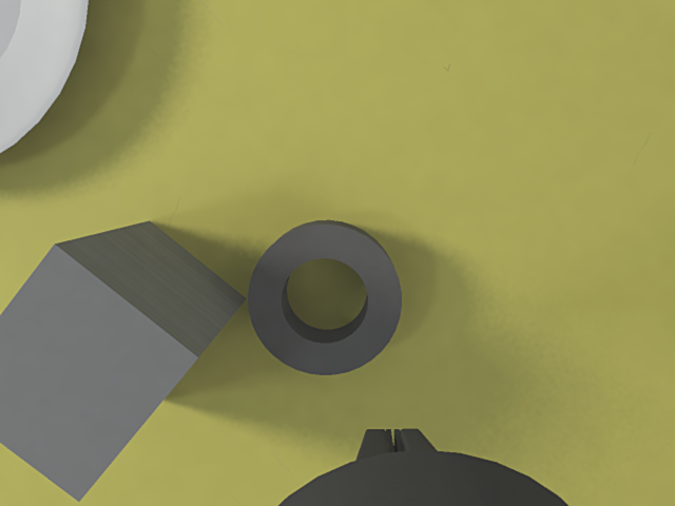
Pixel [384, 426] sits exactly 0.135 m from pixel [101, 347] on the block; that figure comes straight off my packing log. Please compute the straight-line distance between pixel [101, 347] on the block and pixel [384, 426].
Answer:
0.135 m
